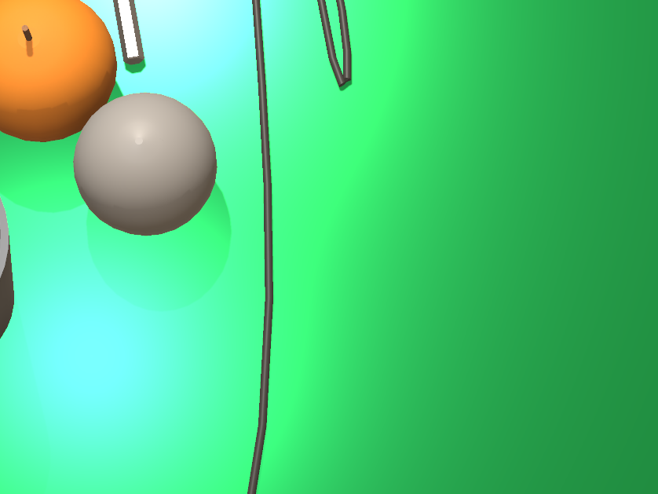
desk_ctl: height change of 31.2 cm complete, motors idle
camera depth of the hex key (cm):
76.6
